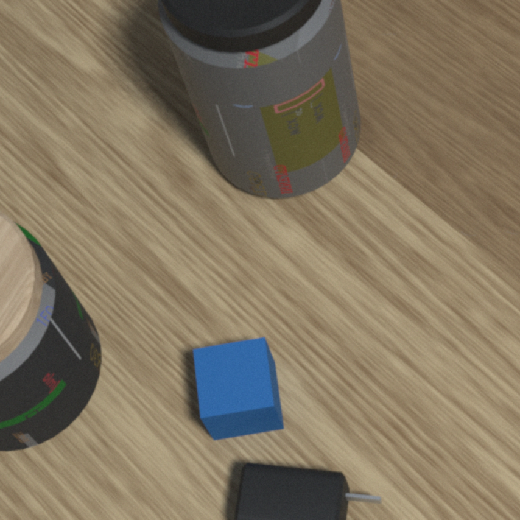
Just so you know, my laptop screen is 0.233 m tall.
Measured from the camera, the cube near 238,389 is 0.602 m away.
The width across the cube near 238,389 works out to 0.035 m.
